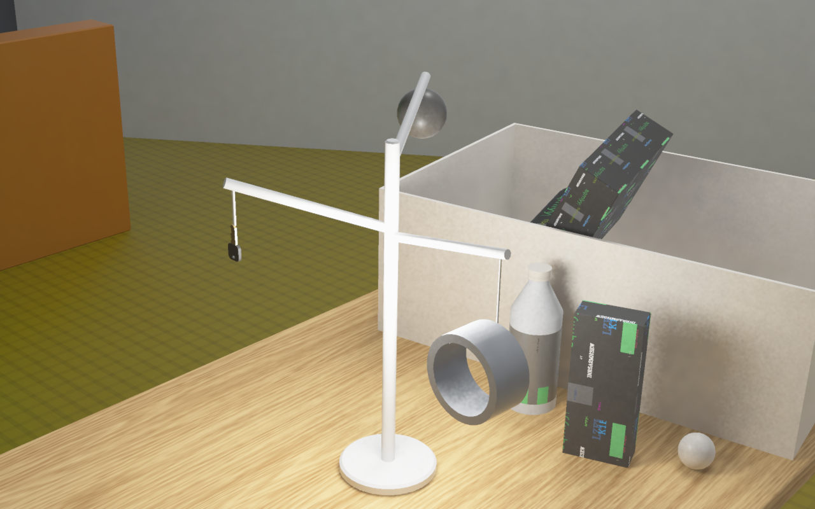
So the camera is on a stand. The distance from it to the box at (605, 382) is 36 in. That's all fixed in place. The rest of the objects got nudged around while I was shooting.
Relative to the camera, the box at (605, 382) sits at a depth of 36 in.
